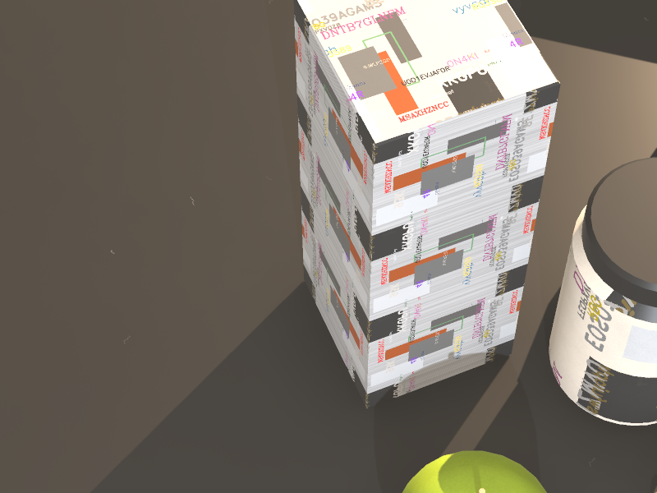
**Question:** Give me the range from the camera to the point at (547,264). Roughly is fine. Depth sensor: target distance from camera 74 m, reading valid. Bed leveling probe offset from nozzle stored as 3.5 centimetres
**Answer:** 74 m can't be right. It looks like about 74 centimetres.

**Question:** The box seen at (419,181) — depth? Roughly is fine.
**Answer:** 57 centimetres.

